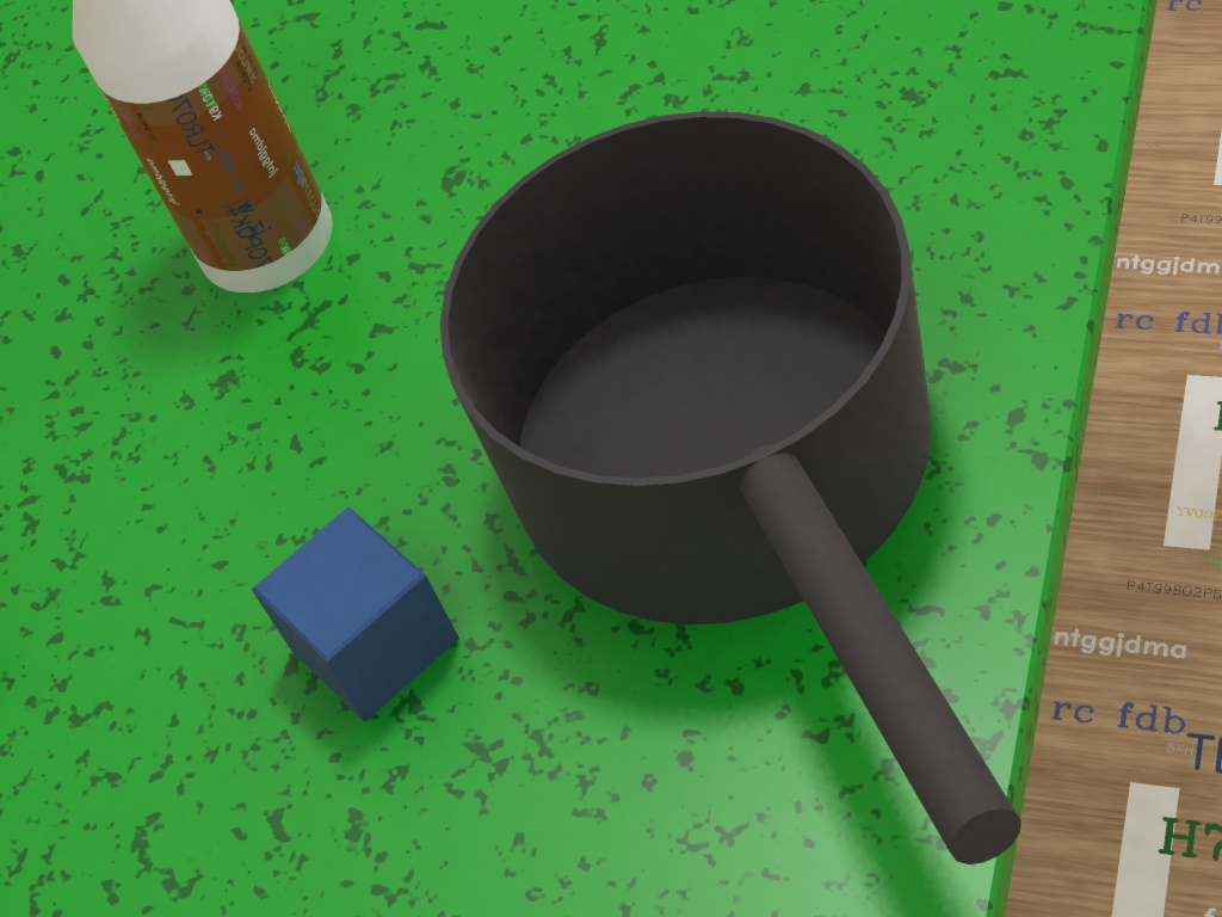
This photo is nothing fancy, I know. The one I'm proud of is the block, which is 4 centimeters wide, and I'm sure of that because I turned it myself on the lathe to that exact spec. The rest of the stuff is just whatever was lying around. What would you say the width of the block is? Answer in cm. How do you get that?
True size = 4.0 cm (from the question)
There's nothing to calculate: the width is 4.0 cm.
